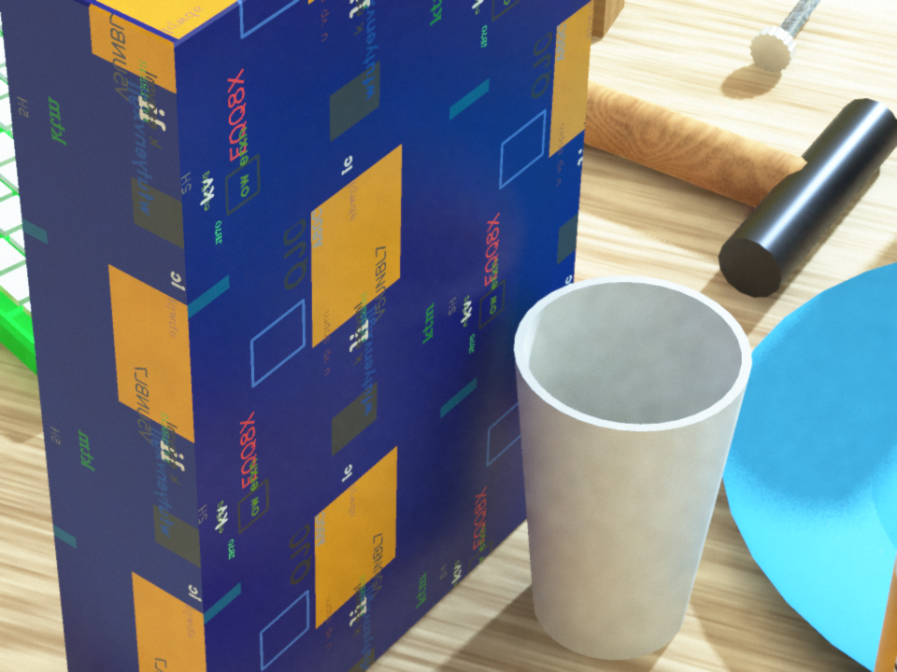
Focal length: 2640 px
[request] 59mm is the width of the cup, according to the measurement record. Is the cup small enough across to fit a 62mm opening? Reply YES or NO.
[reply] YES.
